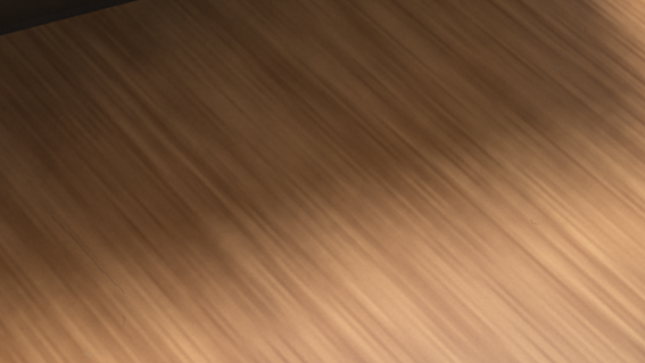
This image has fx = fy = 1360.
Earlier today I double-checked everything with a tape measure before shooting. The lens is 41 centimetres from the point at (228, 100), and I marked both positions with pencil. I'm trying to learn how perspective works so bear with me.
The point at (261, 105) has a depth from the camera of 40.9 centimetres.
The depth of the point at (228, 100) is 41 centimetres.
